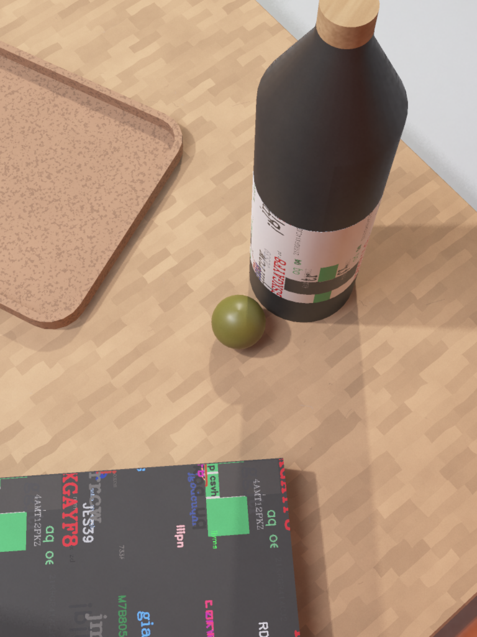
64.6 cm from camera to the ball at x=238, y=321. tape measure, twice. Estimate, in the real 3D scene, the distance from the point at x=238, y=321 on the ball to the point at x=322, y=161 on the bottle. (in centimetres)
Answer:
19.9
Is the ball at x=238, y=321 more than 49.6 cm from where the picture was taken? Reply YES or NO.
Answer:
YES.
